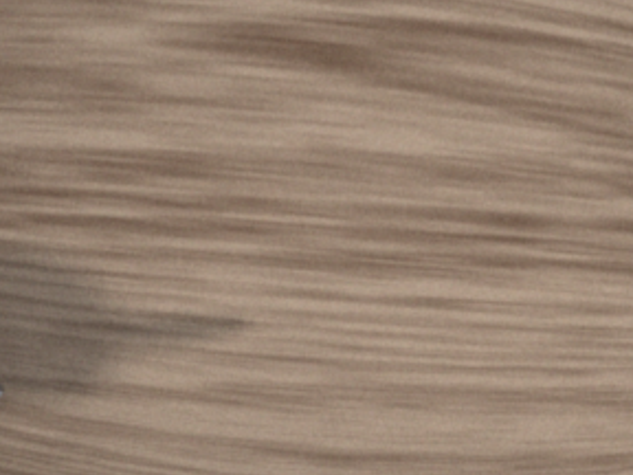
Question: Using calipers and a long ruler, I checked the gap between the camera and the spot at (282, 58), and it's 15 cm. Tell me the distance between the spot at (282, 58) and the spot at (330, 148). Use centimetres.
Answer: ~2.7 centimeters

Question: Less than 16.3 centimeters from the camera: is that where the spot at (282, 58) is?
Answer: Yes

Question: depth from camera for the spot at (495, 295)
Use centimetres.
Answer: ~18.6 centimeters

